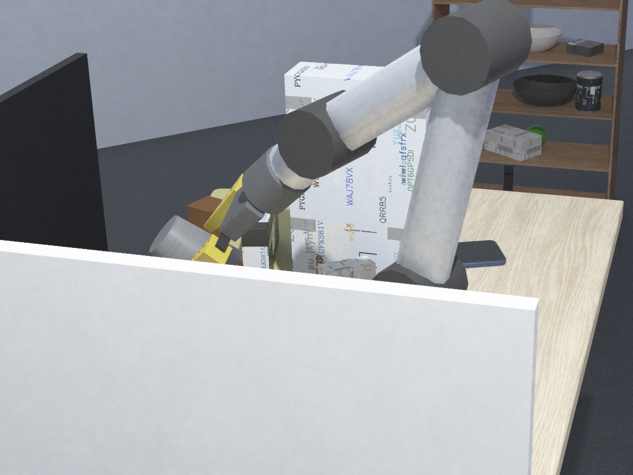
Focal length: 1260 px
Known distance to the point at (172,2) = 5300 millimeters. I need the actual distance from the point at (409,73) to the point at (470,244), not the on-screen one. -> 752 millimeters
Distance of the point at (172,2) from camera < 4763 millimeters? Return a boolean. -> False
